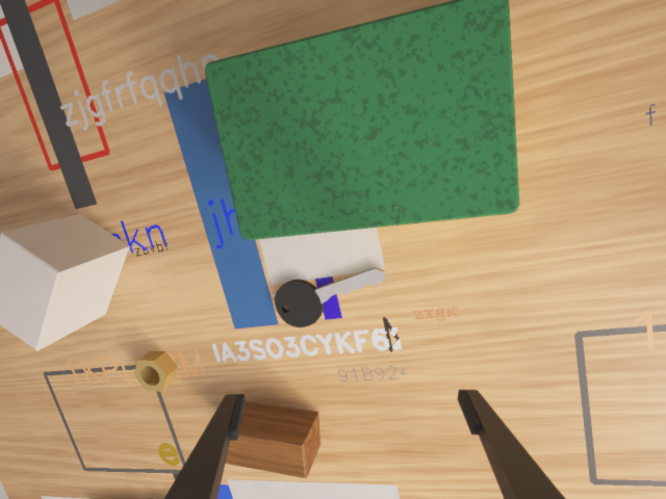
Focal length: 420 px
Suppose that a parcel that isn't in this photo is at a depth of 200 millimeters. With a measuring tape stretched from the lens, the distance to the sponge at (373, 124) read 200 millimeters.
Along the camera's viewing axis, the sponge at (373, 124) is 200 millimeters out.
